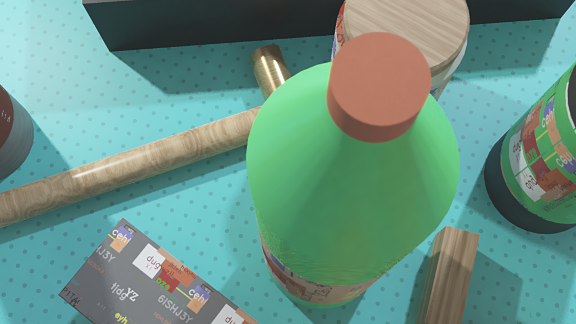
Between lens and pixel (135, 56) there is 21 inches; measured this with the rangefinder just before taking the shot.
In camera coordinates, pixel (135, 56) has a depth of 21 inches.
